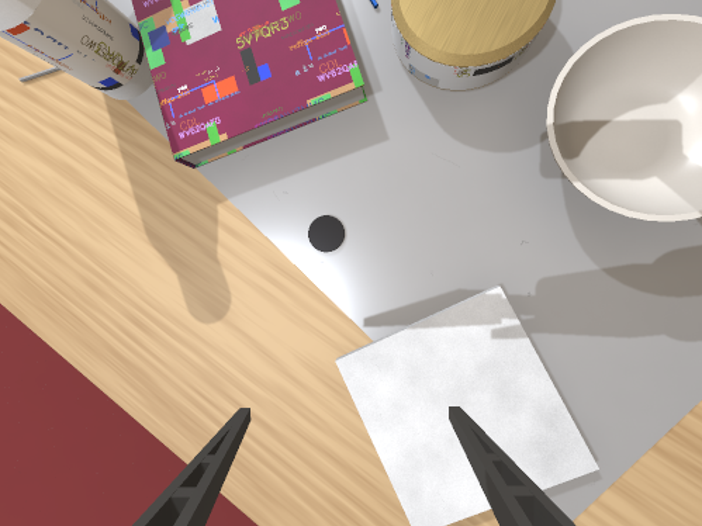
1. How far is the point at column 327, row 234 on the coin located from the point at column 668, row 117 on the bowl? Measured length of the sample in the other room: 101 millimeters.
201 millimeters
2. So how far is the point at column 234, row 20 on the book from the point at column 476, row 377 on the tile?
262 millimeters
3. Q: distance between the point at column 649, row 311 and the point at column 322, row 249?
186 millimeters
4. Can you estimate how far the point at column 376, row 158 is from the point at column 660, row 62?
157 millimeters
